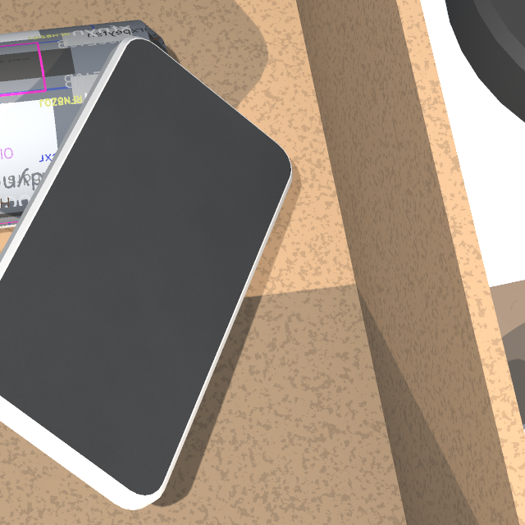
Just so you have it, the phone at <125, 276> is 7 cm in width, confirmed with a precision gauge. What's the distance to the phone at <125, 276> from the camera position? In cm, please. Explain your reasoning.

Physical size ~ 7.0 cm (your figure)
Edge pixels: (23, 212), (231, 326)
Apparent size = sqrt((231 - 23)**2 + (326 - 212)**2) = 237 px
Focal length ~ 1820 px
Distance from the camera = focal length * physical size / apparent size = 1820 * 7.0 / 237 = 53.8 cm
